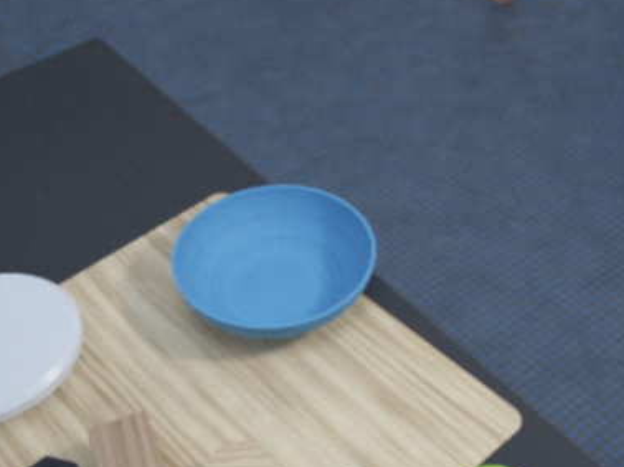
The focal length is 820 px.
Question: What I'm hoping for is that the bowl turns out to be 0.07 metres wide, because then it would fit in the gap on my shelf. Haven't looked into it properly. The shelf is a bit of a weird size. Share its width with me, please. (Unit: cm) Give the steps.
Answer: Distance ≈ 61.1 cm
Opposite edges: (172, 261), (373, 261)
Size in pixels = 373 - 172 = 201 px
True size = distance × size in pixels / focal length = 61.1 × 201 / 820 = 15.0 cm
